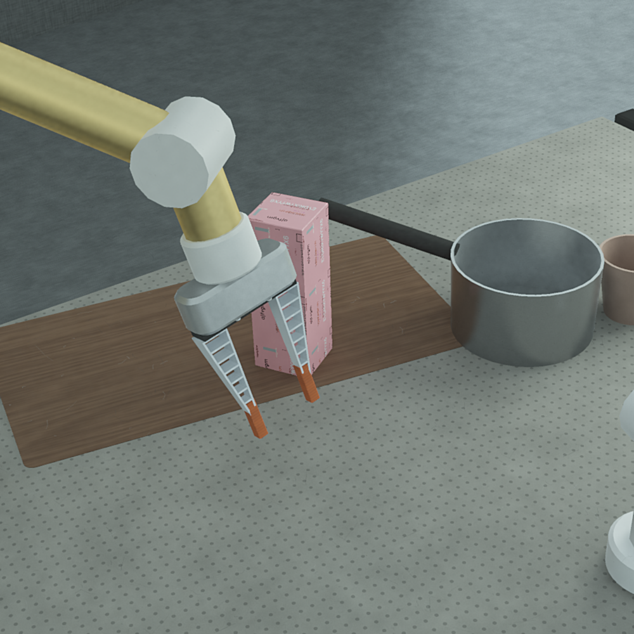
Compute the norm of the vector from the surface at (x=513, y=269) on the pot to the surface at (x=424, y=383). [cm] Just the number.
22.3
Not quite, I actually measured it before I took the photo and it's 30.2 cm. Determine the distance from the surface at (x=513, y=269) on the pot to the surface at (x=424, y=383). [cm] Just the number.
30.2
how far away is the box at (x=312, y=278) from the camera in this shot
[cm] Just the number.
174.3
